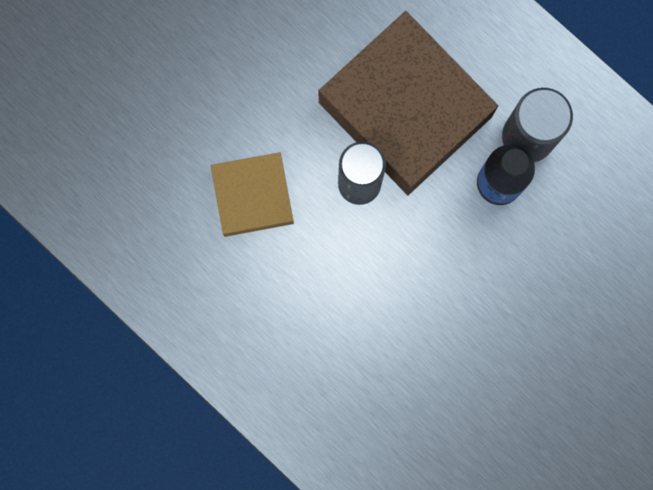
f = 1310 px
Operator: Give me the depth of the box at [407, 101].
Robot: 1.5 metres
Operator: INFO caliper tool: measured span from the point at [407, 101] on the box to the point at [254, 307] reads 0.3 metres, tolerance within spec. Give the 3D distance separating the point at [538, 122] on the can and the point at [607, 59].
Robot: 1 metre
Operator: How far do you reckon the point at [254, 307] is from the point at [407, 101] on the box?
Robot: 0.3 metres
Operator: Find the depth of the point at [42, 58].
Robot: 1.6 metres
